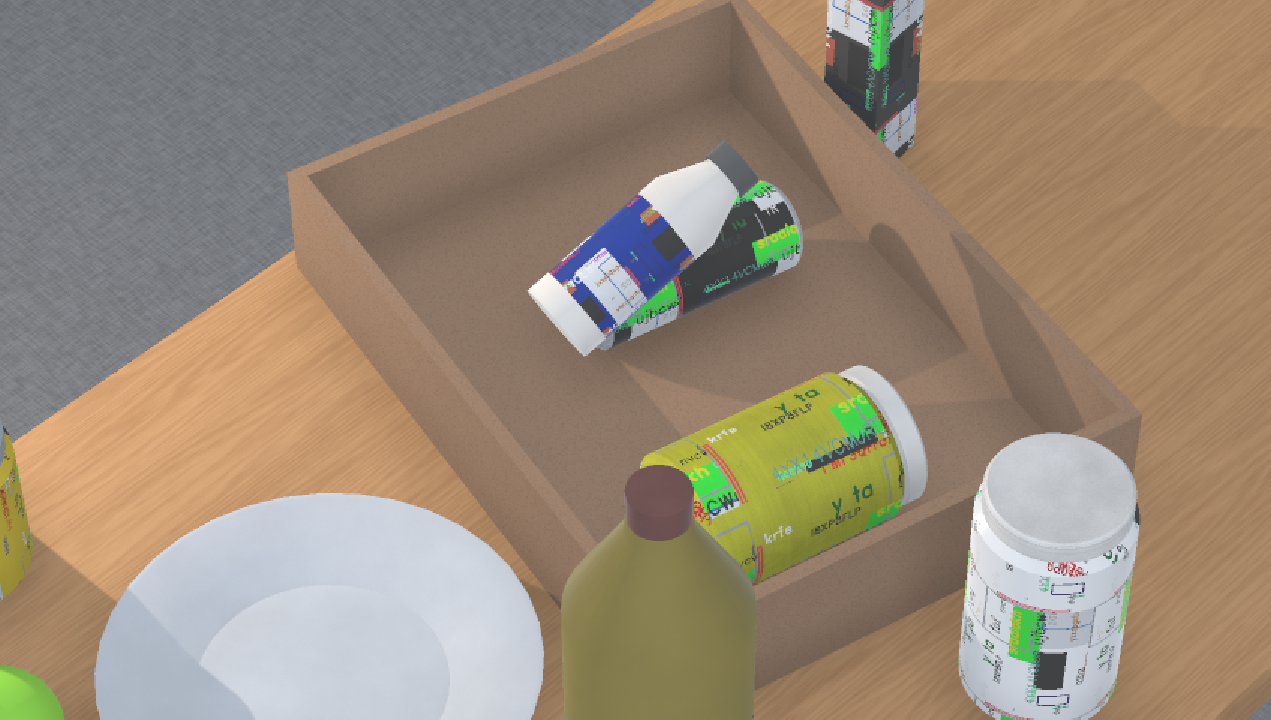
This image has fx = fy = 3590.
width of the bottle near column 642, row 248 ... 5 centimetres.
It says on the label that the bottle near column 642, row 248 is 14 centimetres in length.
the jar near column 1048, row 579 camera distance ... 180 centimetres.
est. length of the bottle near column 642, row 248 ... 14 centimetres.
